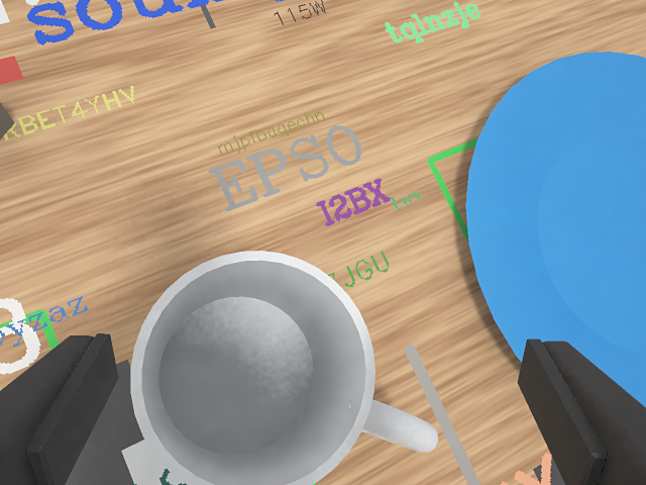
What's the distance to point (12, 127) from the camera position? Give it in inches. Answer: 9.3
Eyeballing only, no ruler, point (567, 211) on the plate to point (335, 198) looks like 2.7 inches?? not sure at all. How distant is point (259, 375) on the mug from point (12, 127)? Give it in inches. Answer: 6
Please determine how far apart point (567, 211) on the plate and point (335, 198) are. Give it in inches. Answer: 4.9
